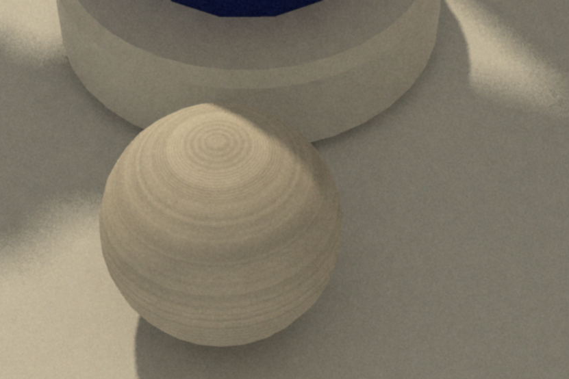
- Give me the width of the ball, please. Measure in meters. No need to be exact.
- I'd estimate 0.06 metres.
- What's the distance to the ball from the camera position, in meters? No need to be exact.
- That's 0.36 metres.
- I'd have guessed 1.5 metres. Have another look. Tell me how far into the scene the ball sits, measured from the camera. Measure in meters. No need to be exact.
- 0.36 metres, roughly.
